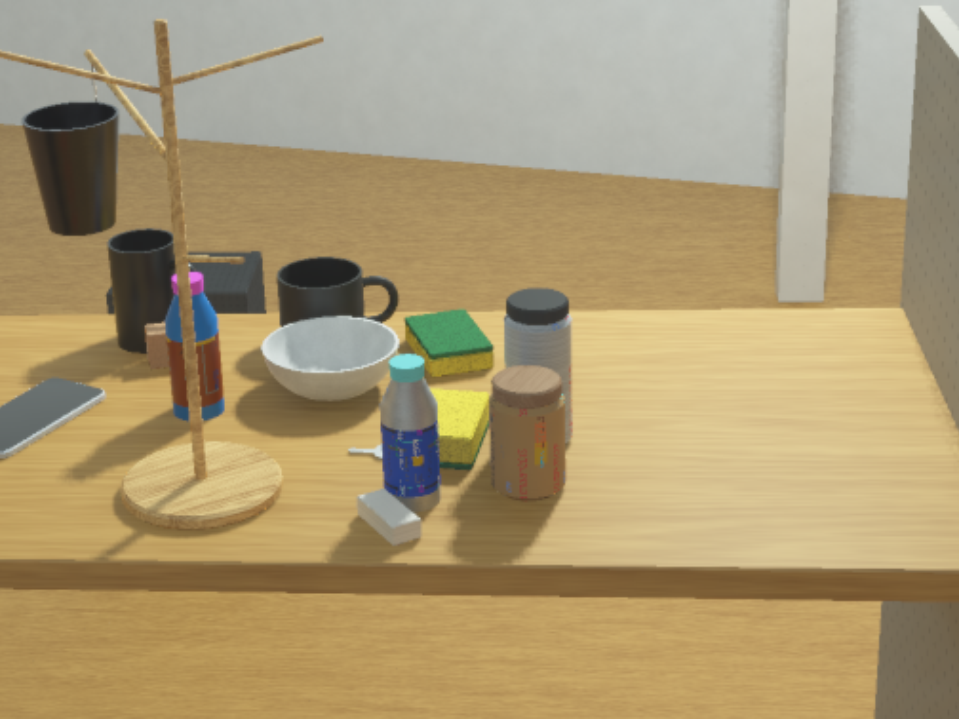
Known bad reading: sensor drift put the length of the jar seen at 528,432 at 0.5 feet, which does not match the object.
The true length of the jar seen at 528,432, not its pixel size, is 0.4 feet.
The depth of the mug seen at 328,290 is 6.3 feet.
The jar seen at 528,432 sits 5.2 feet from the camera.
